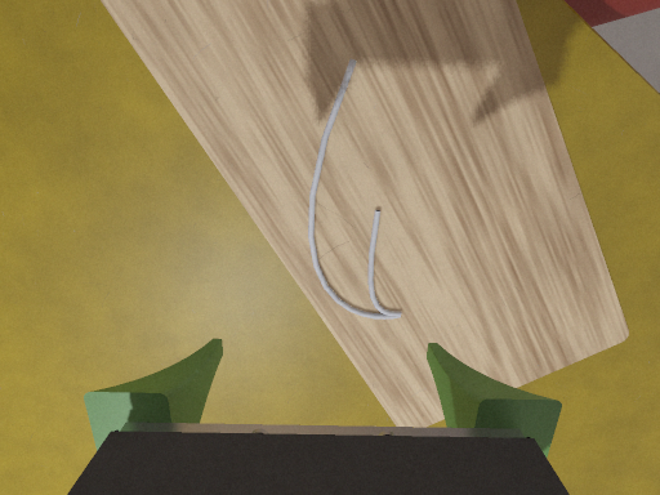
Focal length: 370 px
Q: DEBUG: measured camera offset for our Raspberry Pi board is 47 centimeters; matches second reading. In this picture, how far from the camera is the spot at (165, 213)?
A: 27.1 centimeters
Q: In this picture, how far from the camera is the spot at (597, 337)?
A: 31.4 centimeters
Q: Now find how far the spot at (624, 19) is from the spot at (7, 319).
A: 137.8 centimeters
